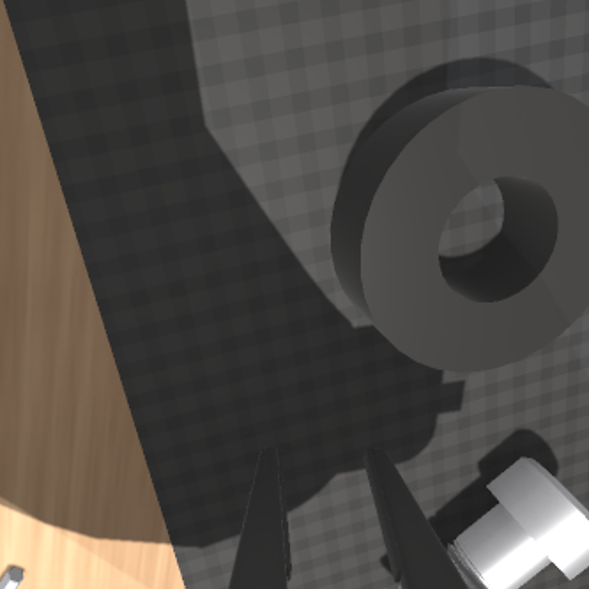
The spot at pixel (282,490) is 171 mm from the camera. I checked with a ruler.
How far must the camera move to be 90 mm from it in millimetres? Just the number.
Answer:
81
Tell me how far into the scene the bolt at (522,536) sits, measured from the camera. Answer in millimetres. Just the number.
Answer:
213
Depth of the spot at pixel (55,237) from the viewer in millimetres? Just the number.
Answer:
141
